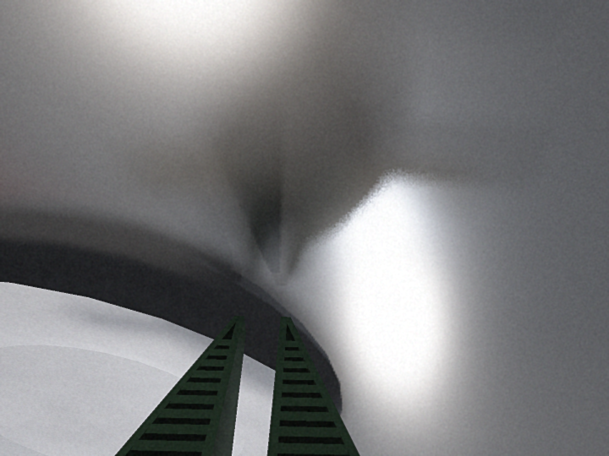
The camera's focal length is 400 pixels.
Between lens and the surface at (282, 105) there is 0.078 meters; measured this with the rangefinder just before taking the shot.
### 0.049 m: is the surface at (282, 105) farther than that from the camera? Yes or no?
yes

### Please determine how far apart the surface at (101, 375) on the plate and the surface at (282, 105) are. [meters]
0.121

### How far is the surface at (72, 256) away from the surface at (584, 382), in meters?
0.165

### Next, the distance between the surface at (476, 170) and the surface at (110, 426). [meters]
0.176

